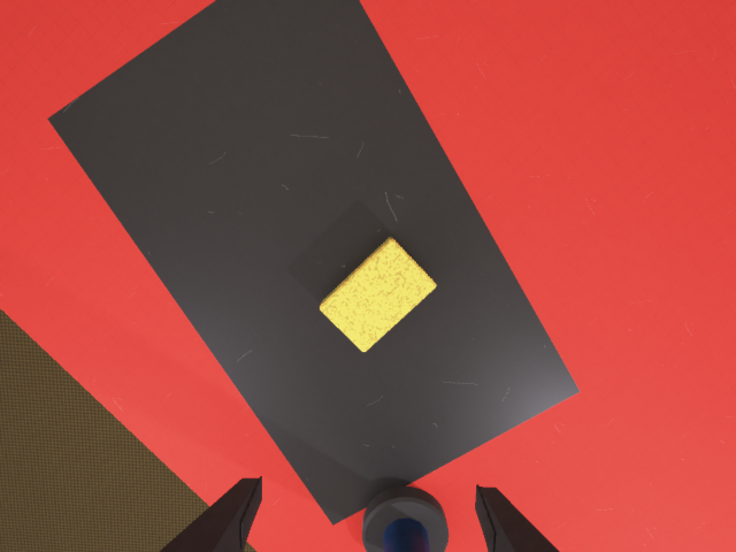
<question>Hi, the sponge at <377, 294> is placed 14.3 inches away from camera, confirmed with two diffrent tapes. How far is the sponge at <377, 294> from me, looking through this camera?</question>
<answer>14.3 inches</answer>
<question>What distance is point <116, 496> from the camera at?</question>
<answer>52.4 inches</answer>
